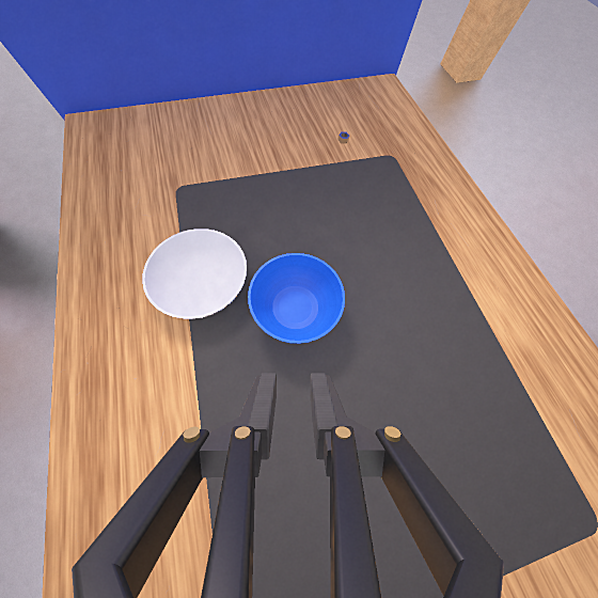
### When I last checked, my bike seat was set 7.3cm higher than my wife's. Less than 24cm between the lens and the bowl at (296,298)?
no

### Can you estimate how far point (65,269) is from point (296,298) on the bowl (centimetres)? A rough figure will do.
I'd say 34cm.

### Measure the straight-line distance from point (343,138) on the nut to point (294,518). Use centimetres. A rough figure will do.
Estimated: 59cm.

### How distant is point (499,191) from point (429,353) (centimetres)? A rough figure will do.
Close to 188cm.

